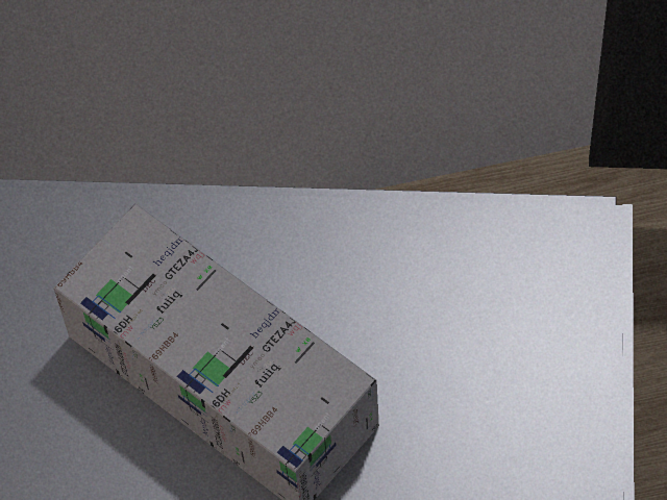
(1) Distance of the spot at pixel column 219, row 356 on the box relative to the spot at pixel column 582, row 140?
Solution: about 1.62 metres
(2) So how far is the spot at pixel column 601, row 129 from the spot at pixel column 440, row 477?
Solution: about 0.43 metres
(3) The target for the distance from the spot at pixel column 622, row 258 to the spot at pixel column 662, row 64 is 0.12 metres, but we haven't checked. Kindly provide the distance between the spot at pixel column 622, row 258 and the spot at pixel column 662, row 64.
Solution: about 0.23 metres
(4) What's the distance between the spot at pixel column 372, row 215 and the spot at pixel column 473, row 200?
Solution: about 0.07 metres
